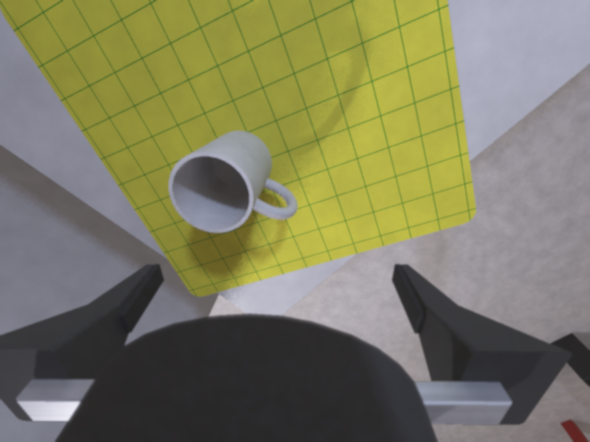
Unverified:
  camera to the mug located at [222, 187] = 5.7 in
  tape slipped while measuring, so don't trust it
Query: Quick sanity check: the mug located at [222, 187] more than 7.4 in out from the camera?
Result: Yes
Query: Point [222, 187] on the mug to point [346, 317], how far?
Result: I'd say 59 in.
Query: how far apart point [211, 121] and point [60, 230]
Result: My estimate is 23.5 in.
